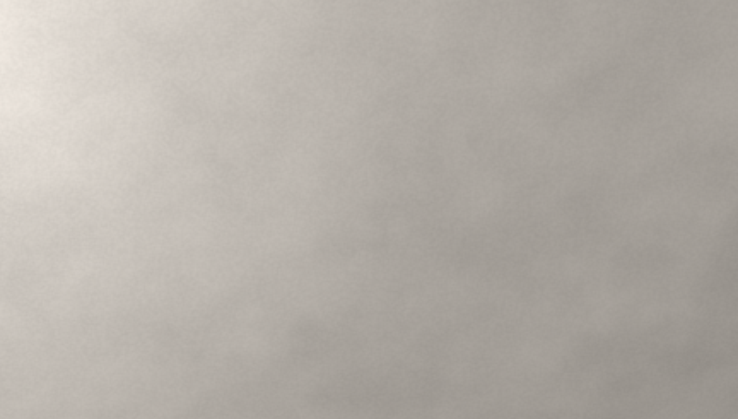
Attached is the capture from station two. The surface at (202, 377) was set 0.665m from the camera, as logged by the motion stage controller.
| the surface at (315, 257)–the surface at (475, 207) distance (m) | 0.042 |
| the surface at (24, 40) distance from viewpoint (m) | 0.589 |
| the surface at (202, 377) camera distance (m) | 0.665 |
